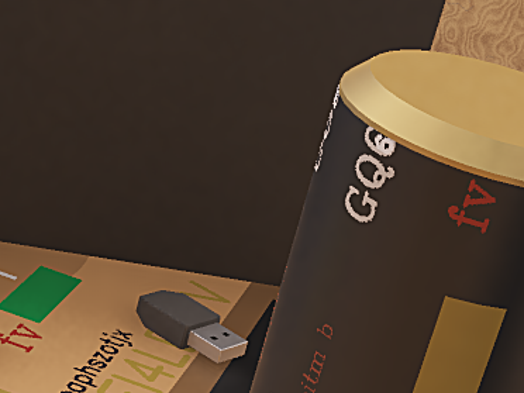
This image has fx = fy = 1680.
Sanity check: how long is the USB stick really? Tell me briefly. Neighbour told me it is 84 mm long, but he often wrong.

It's 34 mm long.

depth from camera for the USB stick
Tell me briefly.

I'd estimate 469 mm.

